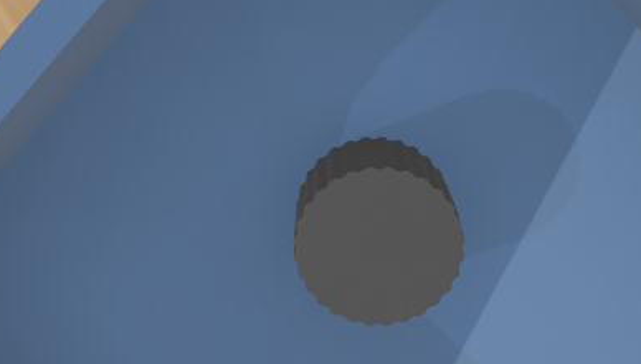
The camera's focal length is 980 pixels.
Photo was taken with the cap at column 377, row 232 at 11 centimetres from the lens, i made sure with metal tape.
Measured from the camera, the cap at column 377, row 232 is 11 centimetres away.
